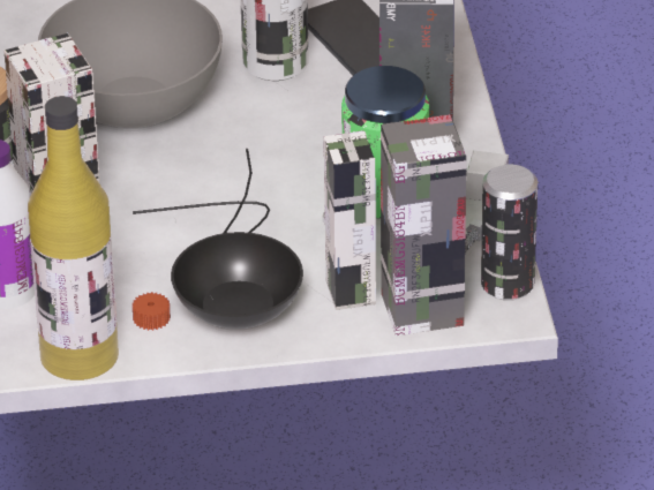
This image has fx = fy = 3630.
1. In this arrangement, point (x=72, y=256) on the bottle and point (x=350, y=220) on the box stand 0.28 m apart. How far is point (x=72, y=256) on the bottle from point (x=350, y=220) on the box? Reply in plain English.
It comes to 0.28 m.
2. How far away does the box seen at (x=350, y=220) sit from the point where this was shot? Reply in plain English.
3.46 m.
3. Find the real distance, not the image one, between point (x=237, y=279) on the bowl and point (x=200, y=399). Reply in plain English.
I get 0.86 m.
